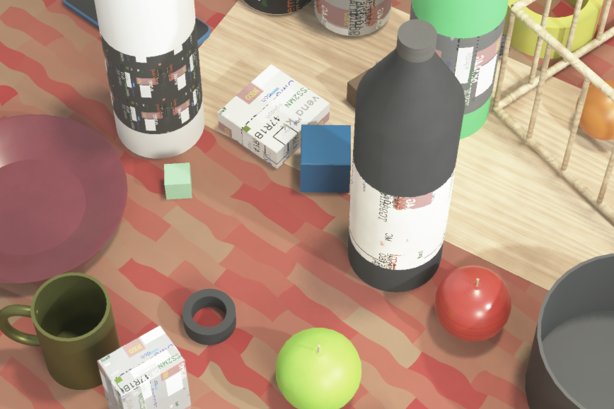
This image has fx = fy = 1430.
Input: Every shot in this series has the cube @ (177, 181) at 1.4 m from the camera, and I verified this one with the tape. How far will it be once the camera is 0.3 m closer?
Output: 1.1 m
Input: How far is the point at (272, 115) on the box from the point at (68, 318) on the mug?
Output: 0.3 m
